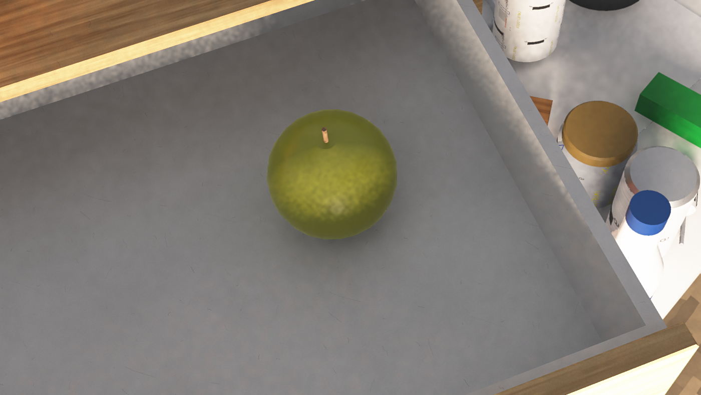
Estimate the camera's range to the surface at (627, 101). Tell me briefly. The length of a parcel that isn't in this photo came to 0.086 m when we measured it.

0.987 m.

